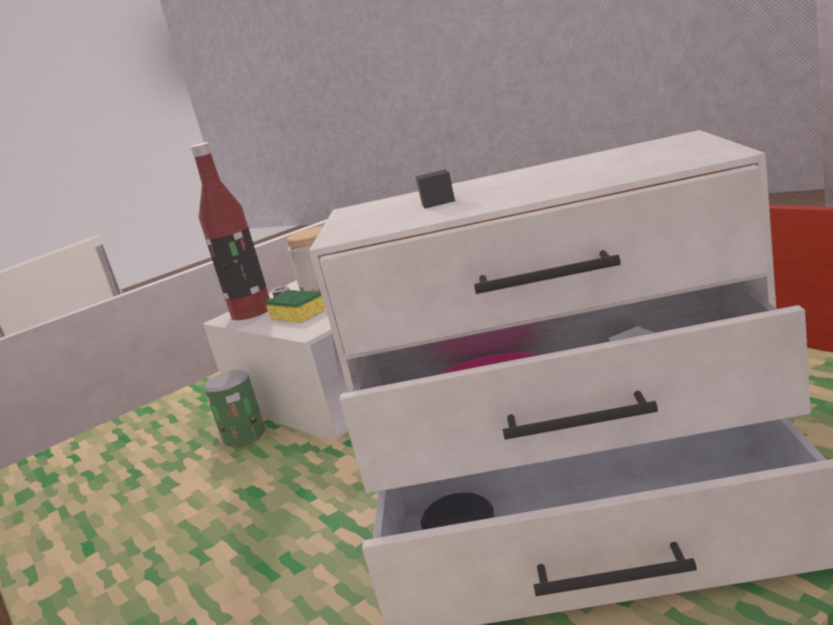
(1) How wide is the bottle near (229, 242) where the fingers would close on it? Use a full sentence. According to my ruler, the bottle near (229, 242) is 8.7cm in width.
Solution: The bottle near (229, 242) has a width of 8.7cm.
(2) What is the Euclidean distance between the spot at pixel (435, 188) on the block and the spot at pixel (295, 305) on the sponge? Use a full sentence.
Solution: Going straight from the spot at pixel (435, 188) on the block to the spot at pixel (295, 305) on the sponge covers 52.5cm.
